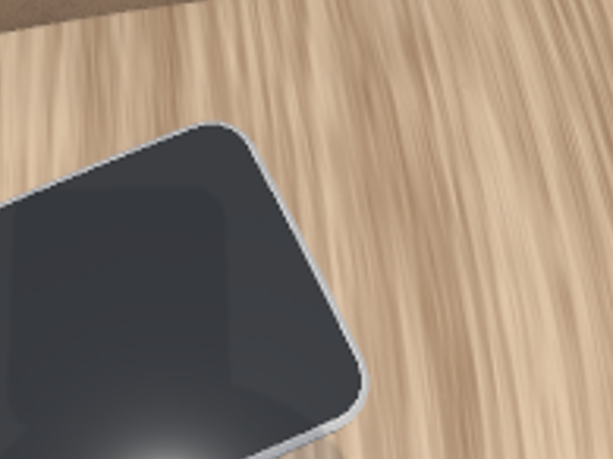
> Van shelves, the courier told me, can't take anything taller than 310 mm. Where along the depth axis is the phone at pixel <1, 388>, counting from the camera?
About 157 mm.
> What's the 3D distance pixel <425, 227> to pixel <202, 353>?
About 62 mm.
